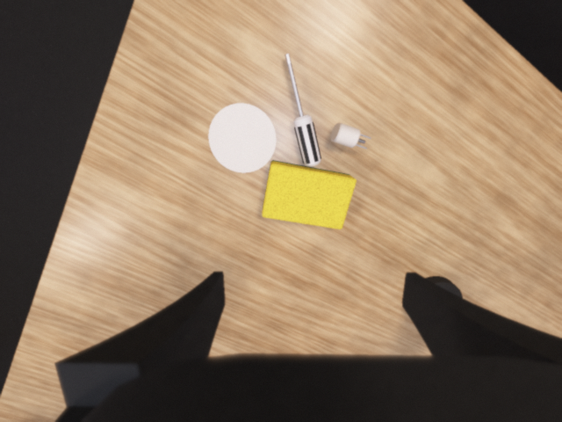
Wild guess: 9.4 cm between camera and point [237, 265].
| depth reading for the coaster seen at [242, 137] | 32.7 cm |
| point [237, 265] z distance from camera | 39.8 cm |
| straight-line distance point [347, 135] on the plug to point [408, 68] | 11.5 cm |
